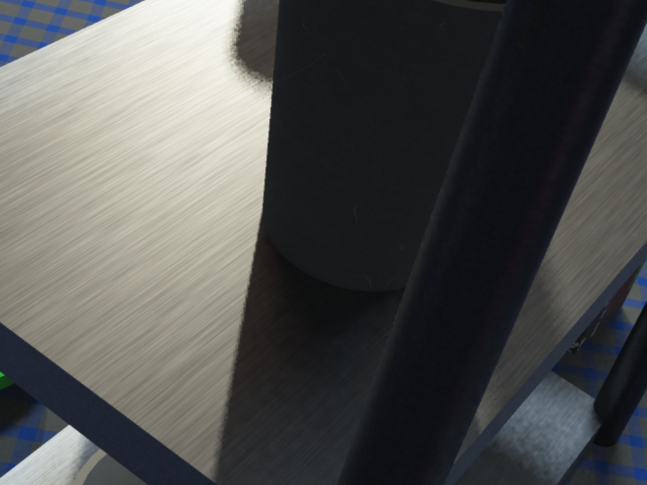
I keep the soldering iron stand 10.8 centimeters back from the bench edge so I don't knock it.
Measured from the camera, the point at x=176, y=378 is 29.4 centimeters away.
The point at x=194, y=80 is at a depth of 38.1 centimeters.
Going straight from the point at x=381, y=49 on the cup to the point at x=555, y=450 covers 35.1 centimeters.
